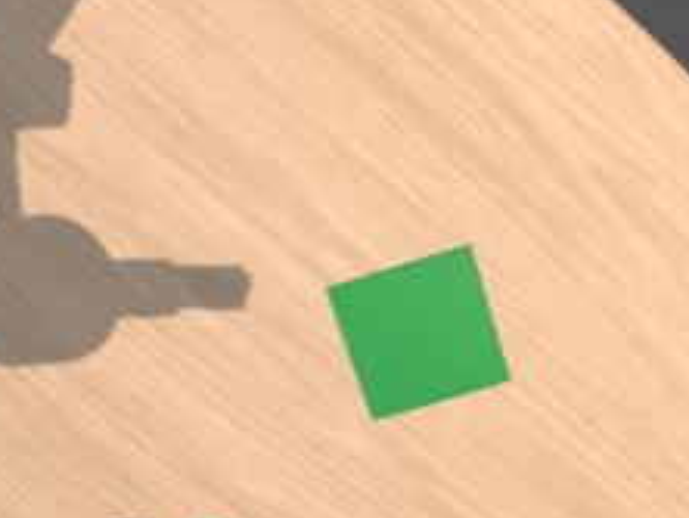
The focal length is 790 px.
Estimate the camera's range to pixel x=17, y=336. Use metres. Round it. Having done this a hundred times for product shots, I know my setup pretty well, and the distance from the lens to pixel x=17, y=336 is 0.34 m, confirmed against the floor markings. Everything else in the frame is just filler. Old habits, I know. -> 0.34 m
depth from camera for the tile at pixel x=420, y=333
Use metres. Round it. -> ~0.32 m
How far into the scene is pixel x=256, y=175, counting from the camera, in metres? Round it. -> ~0.32 m
